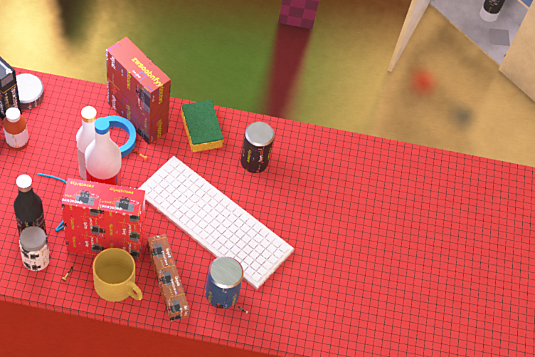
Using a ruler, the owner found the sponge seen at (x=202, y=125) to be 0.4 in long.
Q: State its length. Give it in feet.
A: About 0.4ft, going by the photo. Is 0.4 in a typo?
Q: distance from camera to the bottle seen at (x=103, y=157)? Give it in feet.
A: Depth: 7.1ft.
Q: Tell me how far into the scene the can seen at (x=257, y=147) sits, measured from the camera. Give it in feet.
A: I'd say 7.6ft.
